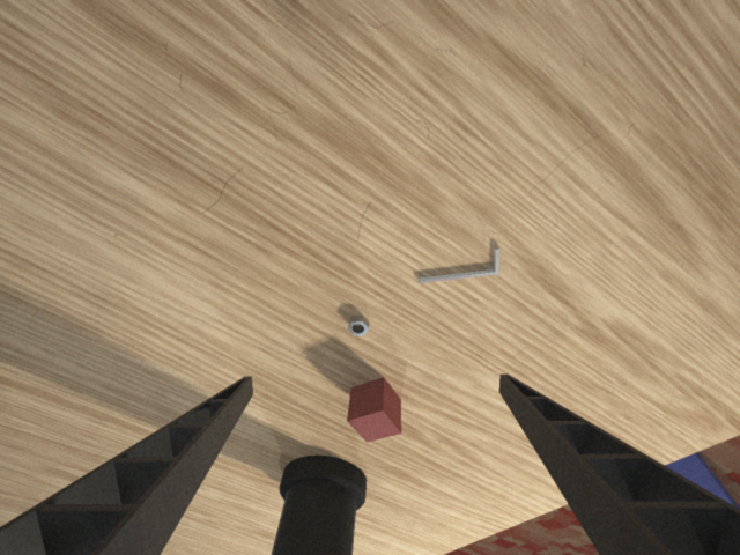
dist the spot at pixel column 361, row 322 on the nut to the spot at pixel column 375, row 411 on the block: 7 centimeters.
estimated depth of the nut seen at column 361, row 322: 23 centimeters.
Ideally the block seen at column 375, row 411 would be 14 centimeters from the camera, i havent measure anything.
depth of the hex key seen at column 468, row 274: 20.9 centimeters.
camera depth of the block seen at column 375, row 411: 24.7 centimeters.
